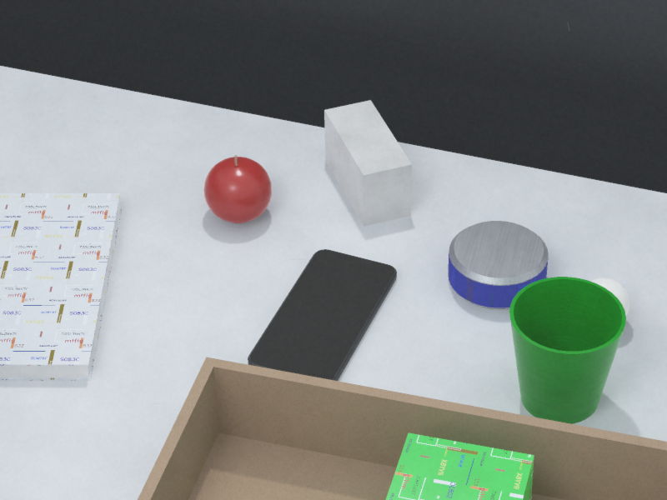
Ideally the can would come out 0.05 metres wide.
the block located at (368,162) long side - 0.12 metres
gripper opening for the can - 0.08 metres
